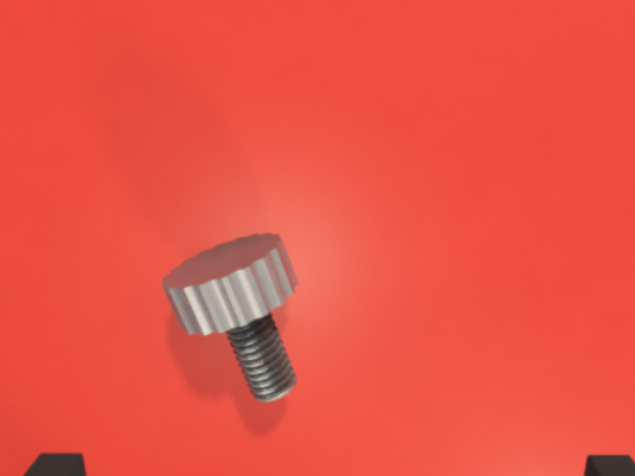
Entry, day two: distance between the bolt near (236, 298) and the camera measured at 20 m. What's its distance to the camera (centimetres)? 20 m can't be right. It looks like about 20.1 cm.
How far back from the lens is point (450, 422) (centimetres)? Roughly 26.9 cm.
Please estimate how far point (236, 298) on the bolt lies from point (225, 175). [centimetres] Roughly 5.9 cm.
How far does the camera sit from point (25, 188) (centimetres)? Roughly 23.9 cm.
